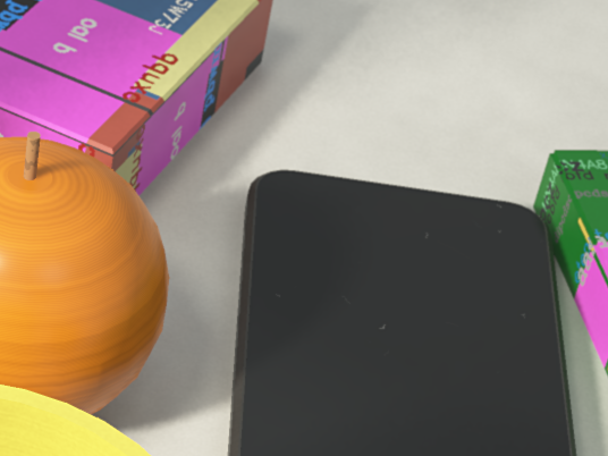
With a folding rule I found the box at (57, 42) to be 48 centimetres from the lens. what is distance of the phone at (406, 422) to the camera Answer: 42.5 centimetres
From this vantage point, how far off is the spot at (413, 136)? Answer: 51.9 centimetres
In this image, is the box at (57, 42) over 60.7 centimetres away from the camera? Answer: No
